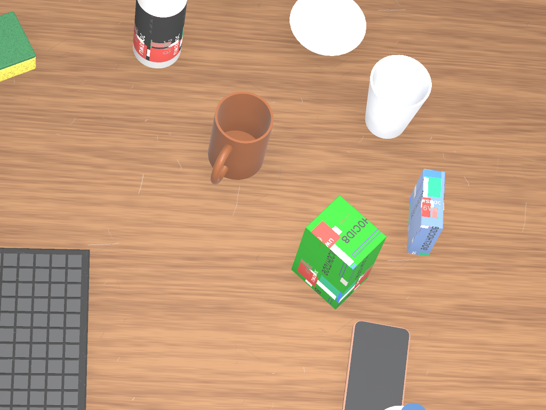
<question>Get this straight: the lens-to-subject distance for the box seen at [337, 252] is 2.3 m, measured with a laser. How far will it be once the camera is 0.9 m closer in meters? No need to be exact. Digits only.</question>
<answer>1.4</answer>
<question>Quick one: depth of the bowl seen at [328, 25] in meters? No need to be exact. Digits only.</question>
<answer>2.7</answer>
